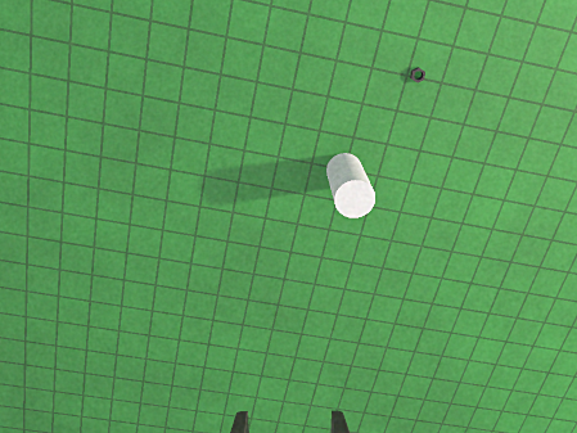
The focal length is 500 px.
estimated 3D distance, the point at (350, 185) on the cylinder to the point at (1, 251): 0.298 m
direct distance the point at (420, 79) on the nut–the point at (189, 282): 0.253 m
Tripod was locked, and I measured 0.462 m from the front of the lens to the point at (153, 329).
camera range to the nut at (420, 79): 0.367 m
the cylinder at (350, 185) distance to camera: 0.343 m
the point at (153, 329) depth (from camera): 0.462 m
